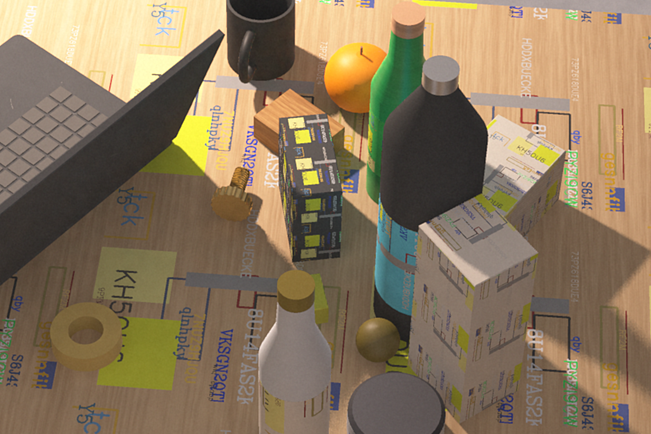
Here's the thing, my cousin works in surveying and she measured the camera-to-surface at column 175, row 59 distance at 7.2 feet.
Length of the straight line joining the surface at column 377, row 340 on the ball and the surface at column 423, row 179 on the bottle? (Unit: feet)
around 0.6 feet

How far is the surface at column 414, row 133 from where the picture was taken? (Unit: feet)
around 5.8 feet

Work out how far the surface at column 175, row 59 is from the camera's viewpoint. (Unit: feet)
7.2 feet

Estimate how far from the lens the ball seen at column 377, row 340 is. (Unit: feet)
around 6.3 feet

